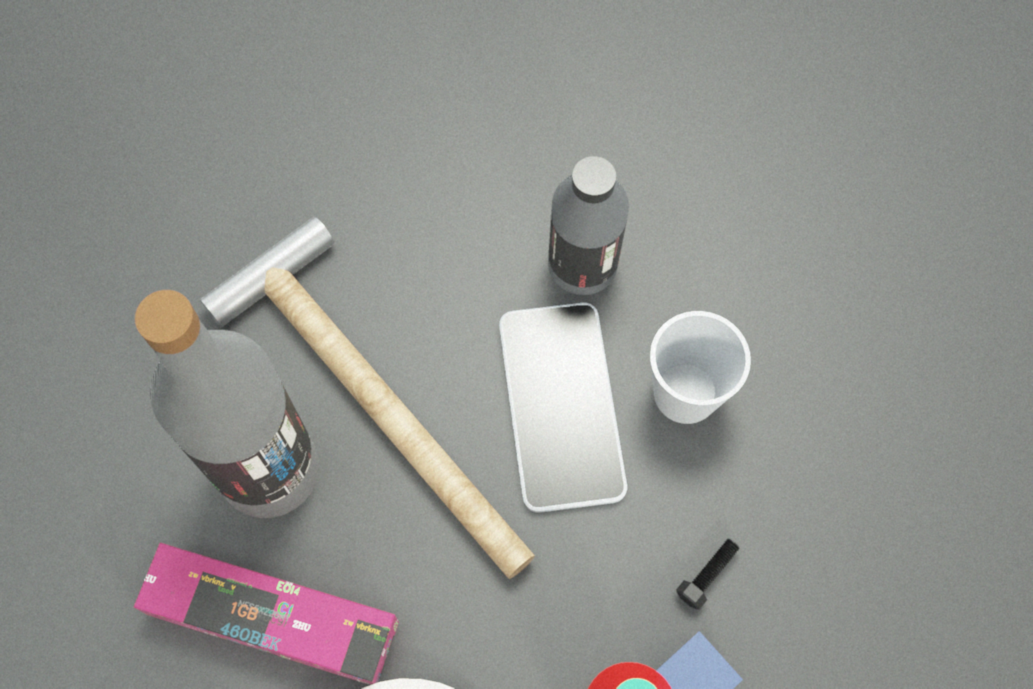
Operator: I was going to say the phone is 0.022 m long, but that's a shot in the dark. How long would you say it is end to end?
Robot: 0.159 m
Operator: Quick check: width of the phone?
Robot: 0.077 m
